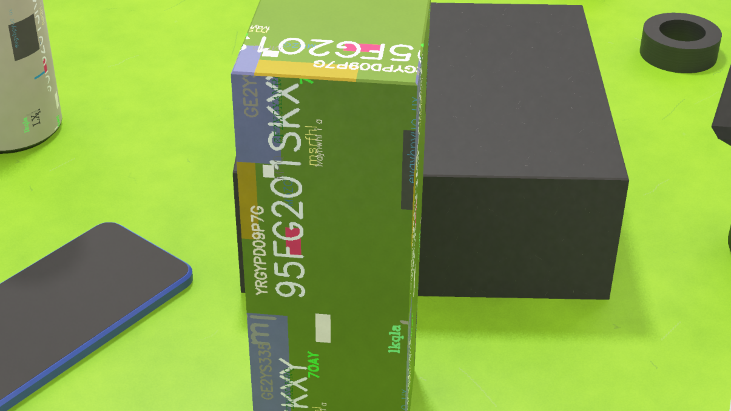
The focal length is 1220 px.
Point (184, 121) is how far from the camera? It's 789 millimeters away.
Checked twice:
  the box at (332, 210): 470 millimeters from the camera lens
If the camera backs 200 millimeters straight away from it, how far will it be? That would be 670 millimeters.
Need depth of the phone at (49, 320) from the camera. 631 millimeters.
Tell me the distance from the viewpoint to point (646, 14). That's 929 millimeters.
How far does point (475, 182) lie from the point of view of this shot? That's 615 millimeters.
